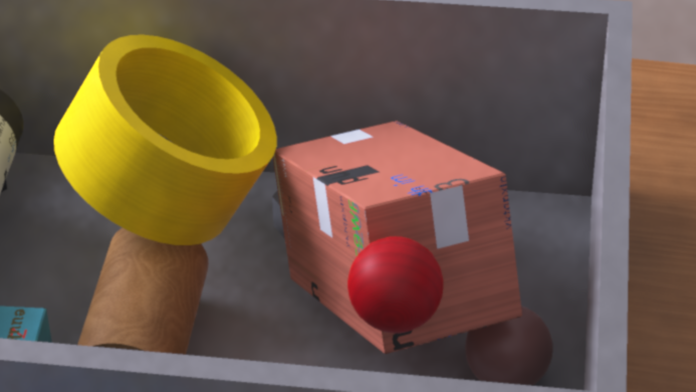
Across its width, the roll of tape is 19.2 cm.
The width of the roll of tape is 19.2 cm.
